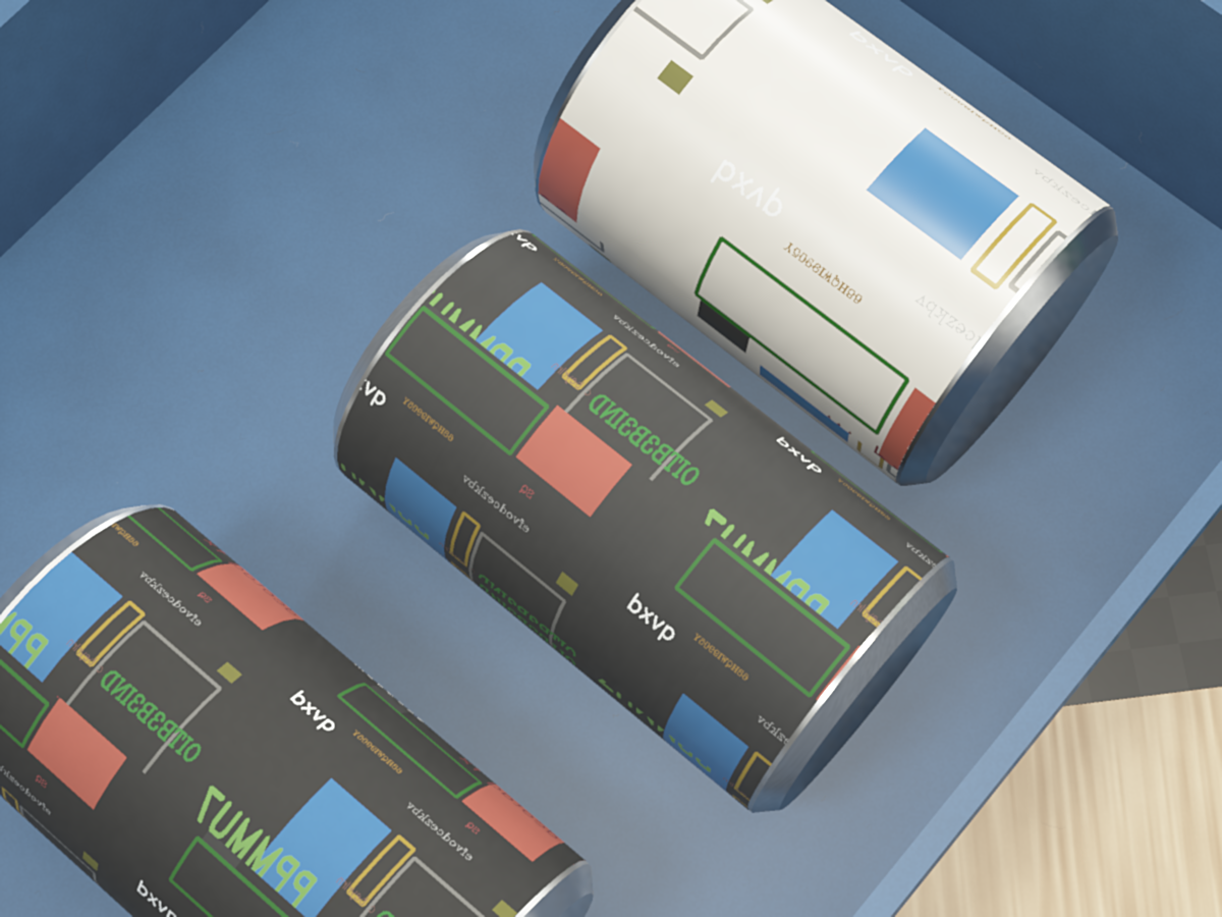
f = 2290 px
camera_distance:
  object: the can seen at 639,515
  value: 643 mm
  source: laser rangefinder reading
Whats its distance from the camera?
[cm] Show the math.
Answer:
Depth ≈ 64.3 cm (given)
No estimate is needed, so the answer is 64.3 cm.
